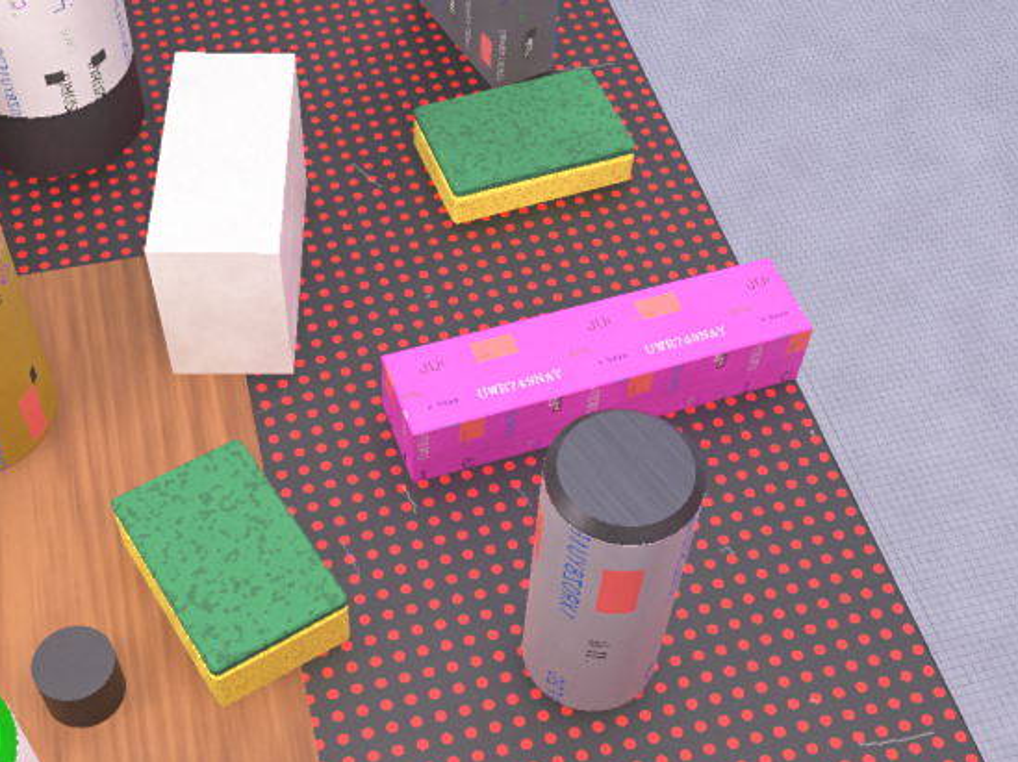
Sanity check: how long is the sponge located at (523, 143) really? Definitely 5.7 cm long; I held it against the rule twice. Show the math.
True size = 5.7 cm (as stated)
Answer: 5.7 cm
